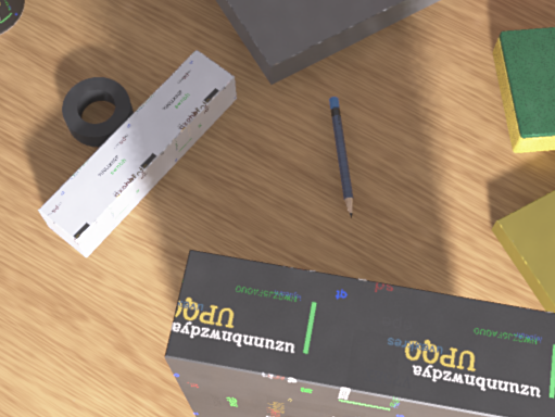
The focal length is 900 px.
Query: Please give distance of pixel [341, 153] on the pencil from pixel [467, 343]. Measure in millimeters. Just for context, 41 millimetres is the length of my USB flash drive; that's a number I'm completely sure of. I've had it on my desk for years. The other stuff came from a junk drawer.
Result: Roughly 357 millimetres in a straight line.
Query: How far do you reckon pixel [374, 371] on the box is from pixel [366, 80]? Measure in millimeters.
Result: About 423 millimetres, straight-line.
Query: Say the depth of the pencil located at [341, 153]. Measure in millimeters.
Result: It's roughly 748 millimetres from the lens.
